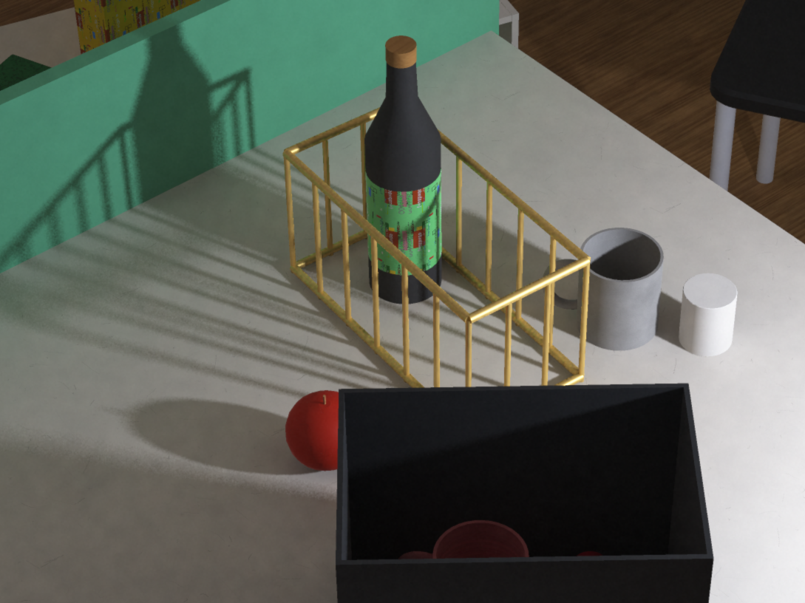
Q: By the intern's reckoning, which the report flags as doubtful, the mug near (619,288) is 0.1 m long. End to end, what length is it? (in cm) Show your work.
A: Depth ~ 231.7 cm
Endpoints: (620, 228), (628, 349)
Size in pixels = sqrt((628 - 620)**2 + (349 - 228)**2) = 121 px
Focal length ~ 2290 px
Actual size = depth * size in pixels / focal length = 231.7 * 121 / 2290 = 12.2 cm
